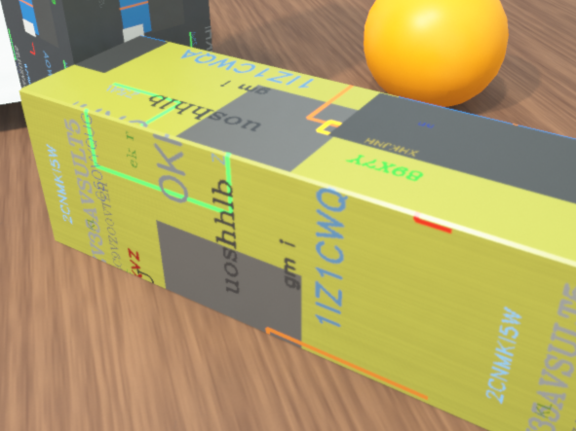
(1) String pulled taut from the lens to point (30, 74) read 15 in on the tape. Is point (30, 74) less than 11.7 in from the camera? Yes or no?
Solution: No
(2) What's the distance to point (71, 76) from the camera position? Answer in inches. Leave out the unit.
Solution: 11.8
